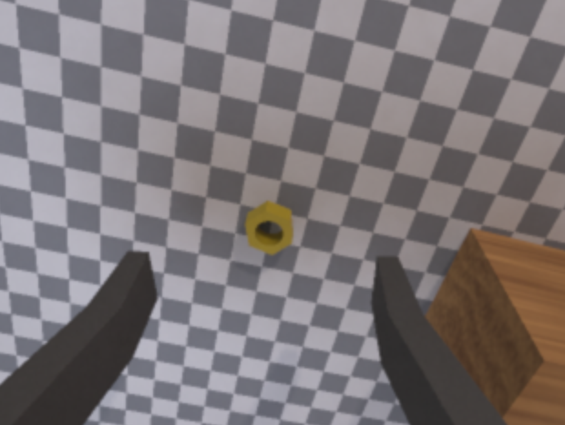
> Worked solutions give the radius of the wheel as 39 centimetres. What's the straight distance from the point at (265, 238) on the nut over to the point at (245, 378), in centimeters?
6.4 centimetres
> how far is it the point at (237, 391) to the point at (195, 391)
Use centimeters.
1.6 centimetres
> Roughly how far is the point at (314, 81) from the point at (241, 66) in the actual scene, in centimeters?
1.9 centimetres
